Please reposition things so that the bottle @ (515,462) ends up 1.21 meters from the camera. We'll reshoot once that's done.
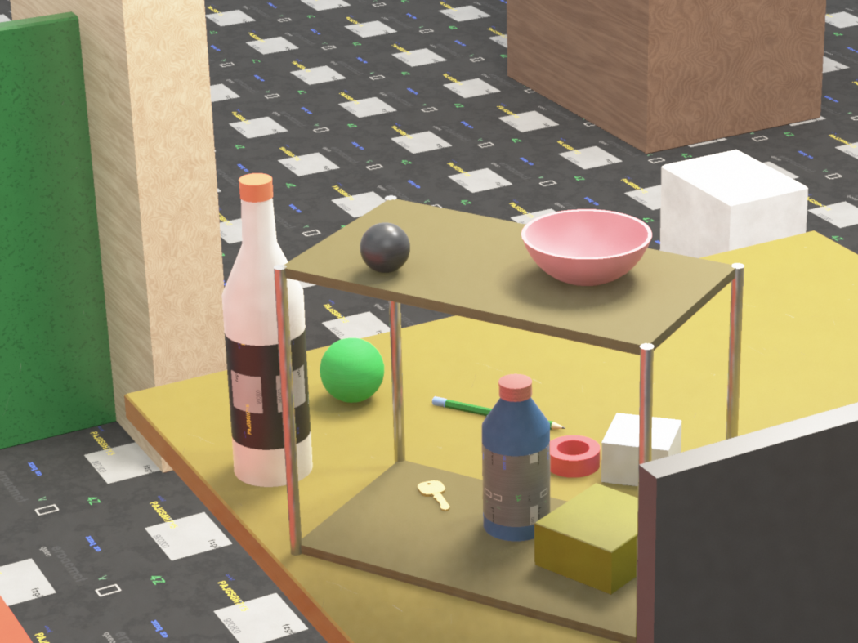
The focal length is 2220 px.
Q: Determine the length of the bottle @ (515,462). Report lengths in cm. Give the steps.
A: Depth ≈ 200.1 cm
Opposite edges: (514, 374), (517, 540)
Size in pixels = √((517 - 514)² + (540 - 374)²) = 166 px
Real size = depth · size in pixels / focal length = 200.1 · 166 / 2220 = 15.0 cm
